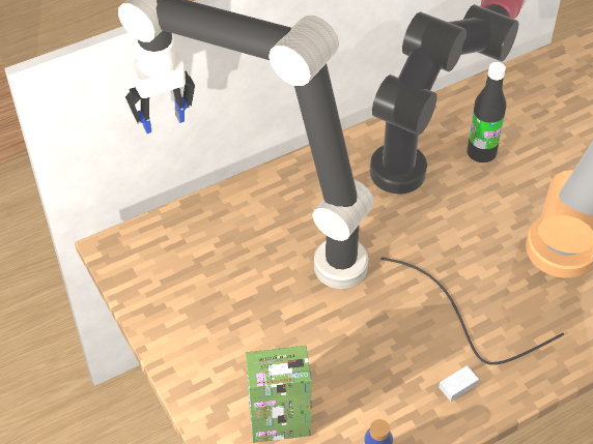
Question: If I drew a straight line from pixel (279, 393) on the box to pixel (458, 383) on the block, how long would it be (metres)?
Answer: 0.34

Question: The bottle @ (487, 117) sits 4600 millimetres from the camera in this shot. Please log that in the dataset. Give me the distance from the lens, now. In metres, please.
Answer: 4.6

